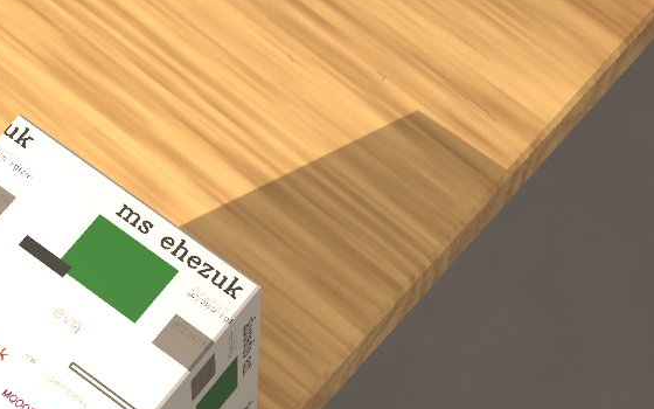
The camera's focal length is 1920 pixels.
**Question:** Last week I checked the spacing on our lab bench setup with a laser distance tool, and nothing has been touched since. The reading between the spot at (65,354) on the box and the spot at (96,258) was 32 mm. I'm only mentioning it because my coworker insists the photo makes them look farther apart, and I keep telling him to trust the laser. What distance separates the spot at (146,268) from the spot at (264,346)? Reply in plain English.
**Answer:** I get 152 mm.

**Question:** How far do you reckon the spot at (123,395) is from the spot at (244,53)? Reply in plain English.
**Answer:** 244 mm

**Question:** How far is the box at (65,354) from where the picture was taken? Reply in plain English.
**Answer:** The camera is 565 mm from the box at (65,354).

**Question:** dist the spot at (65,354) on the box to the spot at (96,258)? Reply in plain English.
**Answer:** The answer is 32 mm.

